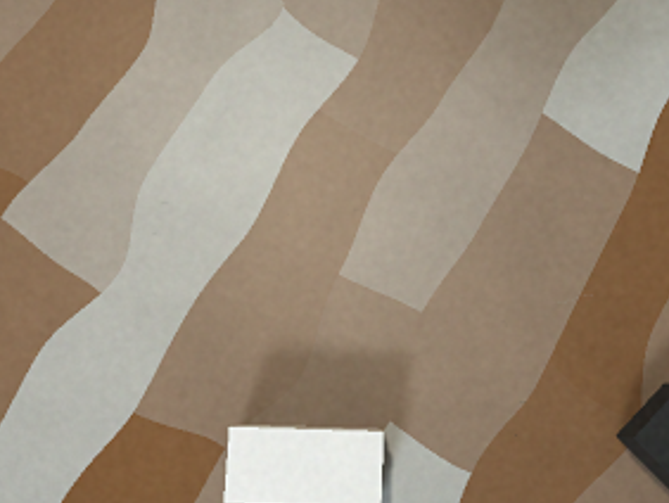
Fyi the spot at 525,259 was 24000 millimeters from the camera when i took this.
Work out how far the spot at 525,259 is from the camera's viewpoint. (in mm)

Roughly 362 millimeters. The 24000 millimeters figure must have the wrong number or unit.

